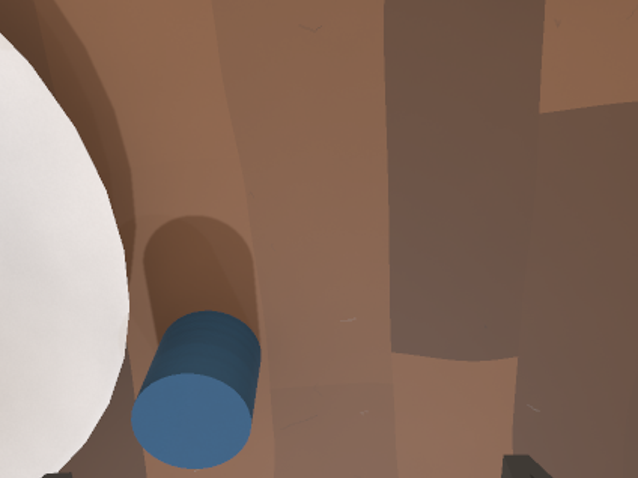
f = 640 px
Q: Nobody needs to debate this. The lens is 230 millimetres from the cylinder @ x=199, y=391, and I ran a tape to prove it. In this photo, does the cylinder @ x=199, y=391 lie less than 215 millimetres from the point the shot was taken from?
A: No.
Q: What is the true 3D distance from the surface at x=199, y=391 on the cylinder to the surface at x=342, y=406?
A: 82 millimetres.
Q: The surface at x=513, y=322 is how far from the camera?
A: 271 millimetres.
